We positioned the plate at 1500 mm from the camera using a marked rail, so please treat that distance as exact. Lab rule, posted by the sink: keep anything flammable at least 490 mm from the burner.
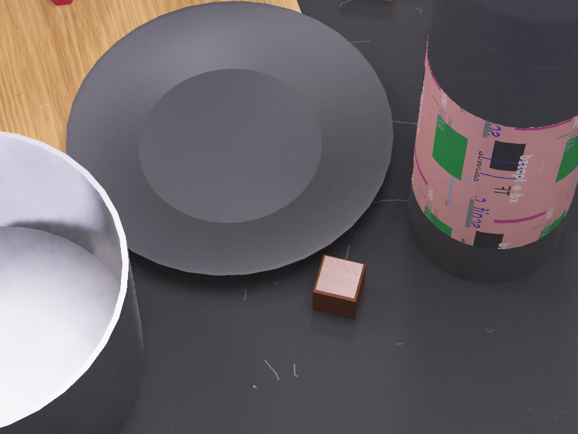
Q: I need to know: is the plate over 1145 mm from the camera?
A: yes
